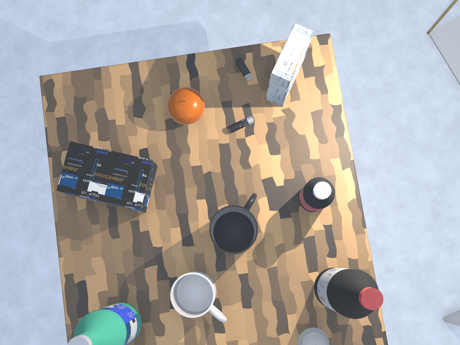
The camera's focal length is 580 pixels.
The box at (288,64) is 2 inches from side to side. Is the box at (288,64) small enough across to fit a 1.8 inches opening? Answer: No
